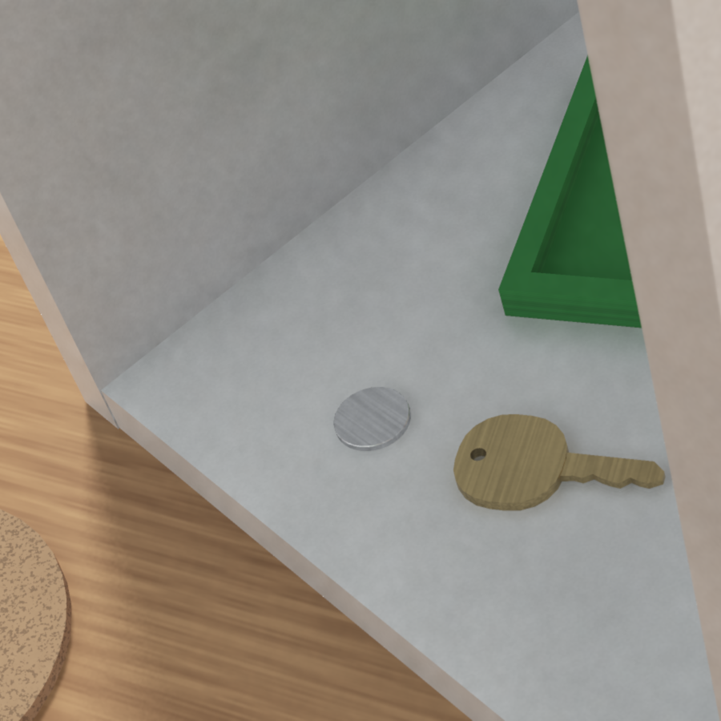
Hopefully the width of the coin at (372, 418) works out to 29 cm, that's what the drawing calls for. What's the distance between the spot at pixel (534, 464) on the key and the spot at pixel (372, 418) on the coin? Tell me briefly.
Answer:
About 4.7 cm apart.
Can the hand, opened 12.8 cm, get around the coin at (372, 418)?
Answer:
Yes.
